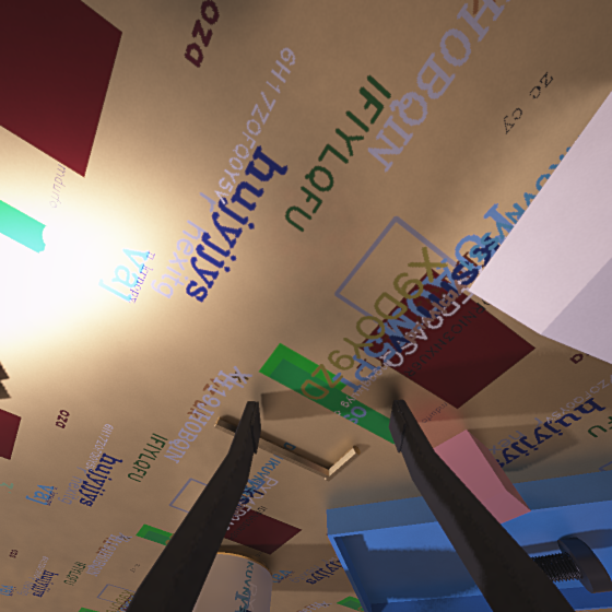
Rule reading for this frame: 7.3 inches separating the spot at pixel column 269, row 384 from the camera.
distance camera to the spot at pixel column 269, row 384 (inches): 7.3
